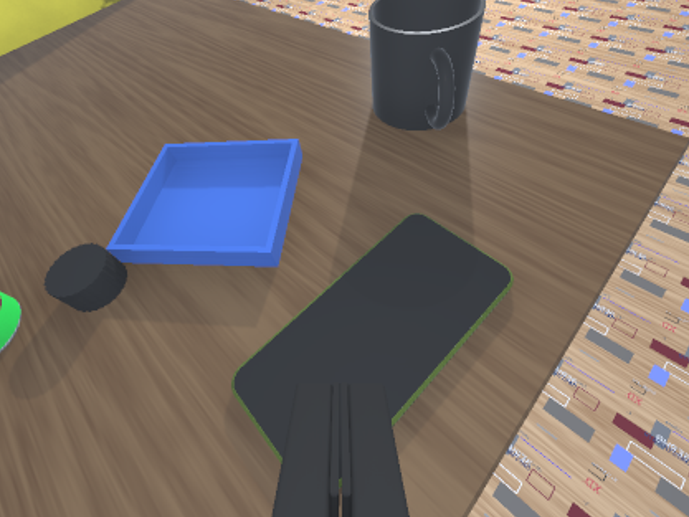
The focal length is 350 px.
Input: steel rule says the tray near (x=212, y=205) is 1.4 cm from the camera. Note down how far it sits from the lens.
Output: Roughly 26.3 cm. The 1.4 cm figure must have the wrong number or unit.
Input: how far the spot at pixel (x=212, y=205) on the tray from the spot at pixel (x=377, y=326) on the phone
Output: 16 cm.
